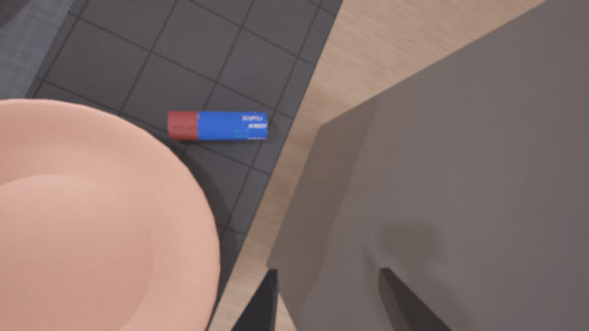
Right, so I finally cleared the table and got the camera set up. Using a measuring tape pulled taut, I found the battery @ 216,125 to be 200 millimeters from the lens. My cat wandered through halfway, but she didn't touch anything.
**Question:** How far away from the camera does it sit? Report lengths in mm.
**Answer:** 200

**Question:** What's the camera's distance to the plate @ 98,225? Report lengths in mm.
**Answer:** 193

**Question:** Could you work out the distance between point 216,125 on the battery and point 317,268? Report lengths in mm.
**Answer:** 436

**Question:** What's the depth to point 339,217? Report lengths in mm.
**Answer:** 554

